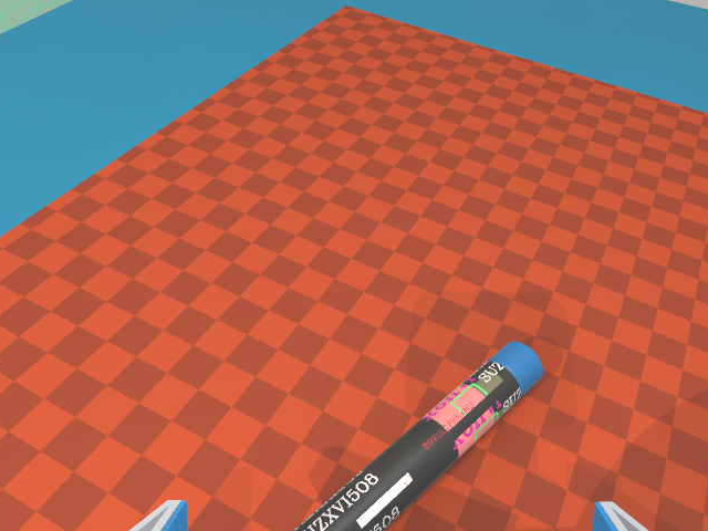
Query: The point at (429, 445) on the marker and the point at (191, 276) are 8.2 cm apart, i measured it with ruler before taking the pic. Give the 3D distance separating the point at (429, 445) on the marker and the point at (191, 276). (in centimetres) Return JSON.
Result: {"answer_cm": 8.2}
